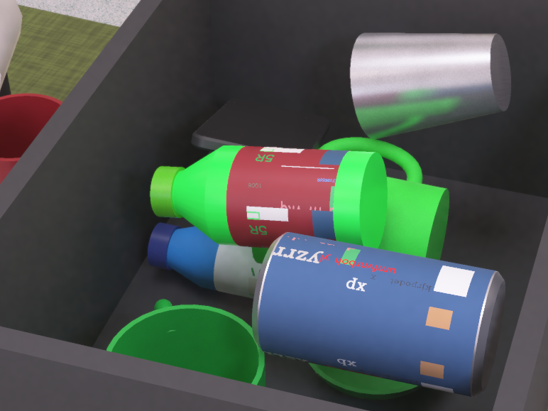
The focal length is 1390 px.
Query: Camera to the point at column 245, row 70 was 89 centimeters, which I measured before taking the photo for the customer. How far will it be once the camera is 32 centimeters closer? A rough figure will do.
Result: 57 centimeters
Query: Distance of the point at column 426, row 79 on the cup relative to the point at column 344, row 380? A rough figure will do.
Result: 17 centimeters
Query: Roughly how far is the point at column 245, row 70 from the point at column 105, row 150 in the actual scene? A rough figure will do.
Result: 17 centimeters
